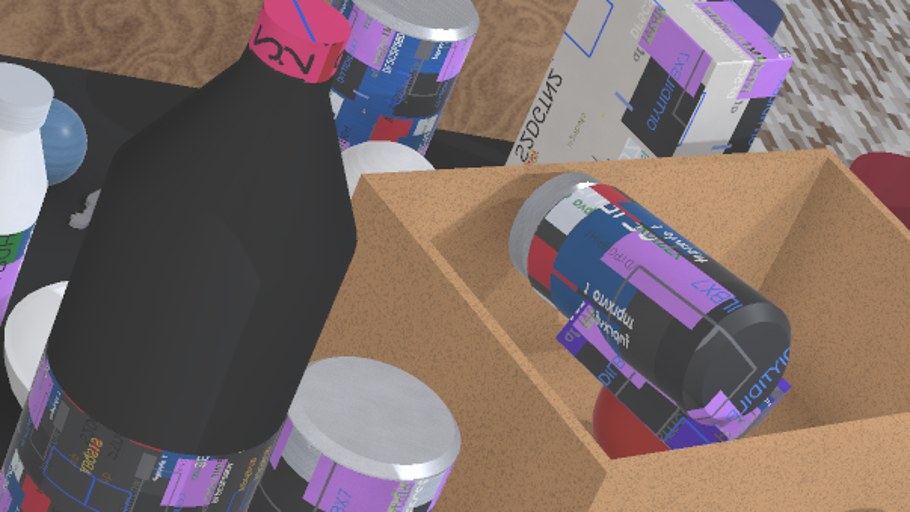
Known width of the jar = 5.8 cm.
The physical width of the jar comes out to 5.8 cm.
